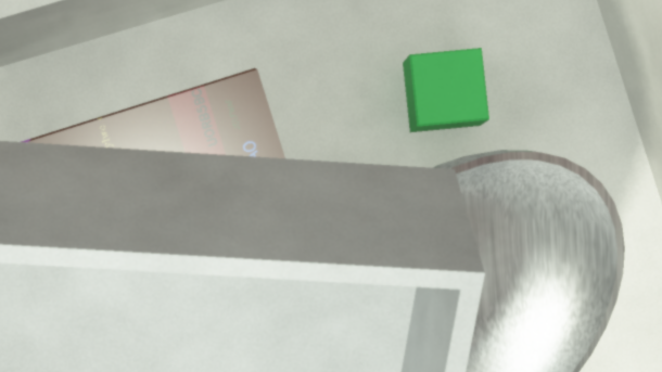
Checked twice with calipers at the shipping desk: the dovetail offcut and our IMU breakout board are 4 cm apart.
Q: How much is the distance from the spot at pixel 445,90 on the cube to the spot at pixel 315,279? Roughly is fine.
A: ~23 cm
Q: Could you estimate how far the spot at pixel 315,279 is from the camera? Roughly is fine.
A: ~63 cm
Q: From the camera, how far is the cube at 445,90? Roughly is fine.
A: ~85 cm
